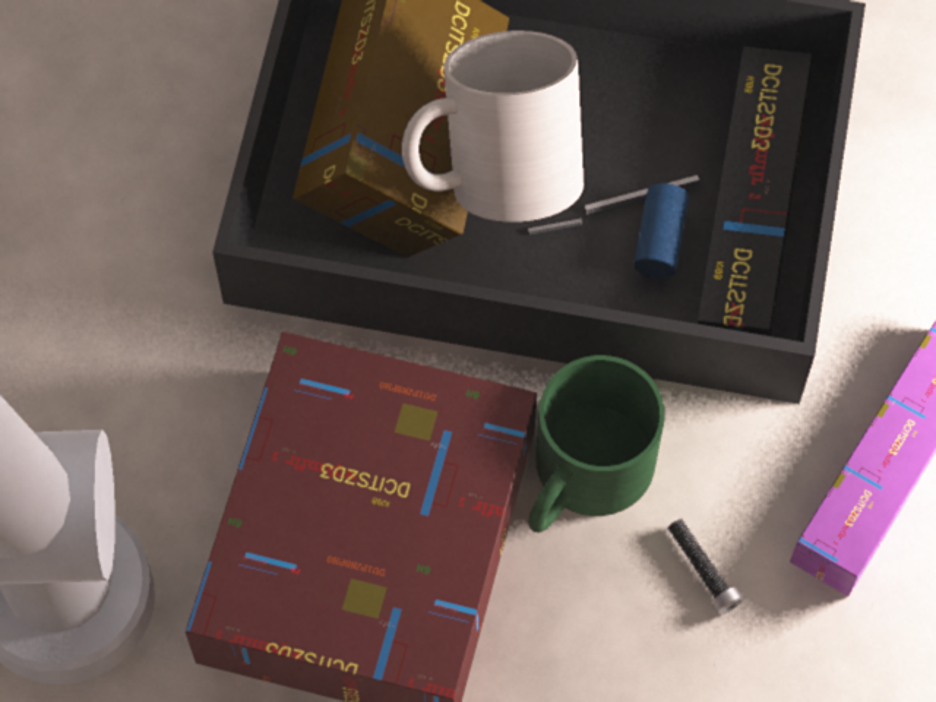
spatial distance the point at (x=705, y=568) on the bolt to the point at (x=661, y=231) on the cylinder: 0.7 feet.
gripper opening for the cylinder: 0.1 feet.
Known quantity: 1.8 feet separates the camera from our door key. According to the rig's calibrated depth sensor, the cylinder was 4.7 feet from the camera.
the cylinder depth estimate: 4.7 feet.
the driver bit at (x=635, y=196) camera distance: 4.8 feet.
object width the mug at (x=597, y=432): 0.2 feet.
